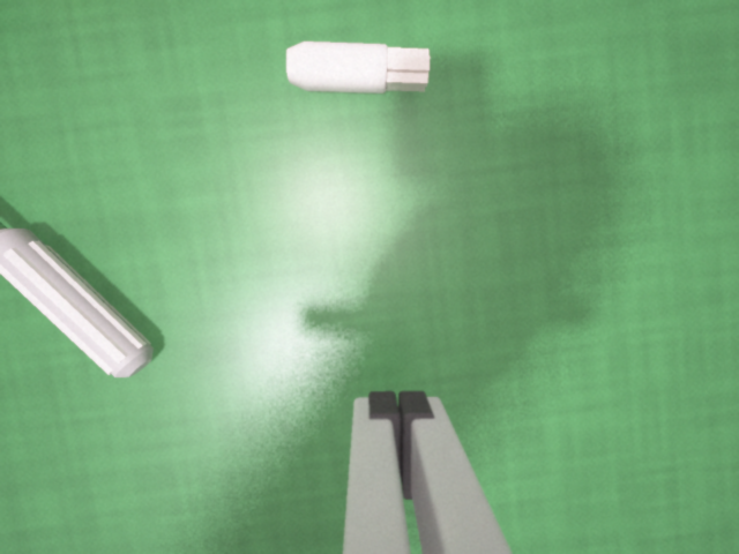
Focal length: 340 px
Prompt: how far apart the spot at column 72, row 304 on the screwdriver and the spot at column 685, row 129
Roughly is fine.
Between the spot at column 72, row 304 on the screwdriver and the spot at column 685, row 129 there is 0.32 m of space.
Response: 0.32 m

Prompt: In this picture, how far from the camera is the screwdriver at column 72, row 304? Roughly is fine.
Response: 0.16 m

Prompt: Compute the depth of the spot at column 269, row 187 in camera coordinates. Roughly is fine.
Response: 0.18 m

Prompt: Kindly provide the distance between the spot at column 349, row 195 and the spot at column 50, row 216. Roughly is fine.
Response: 0.15 m

